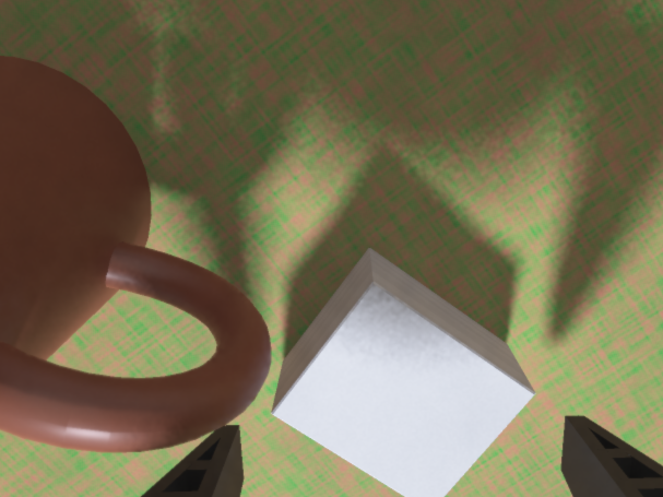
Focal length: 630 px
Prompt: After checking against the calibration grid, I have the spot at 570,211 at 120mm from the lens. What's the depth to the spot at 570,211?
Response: Using the given value, 120mm.

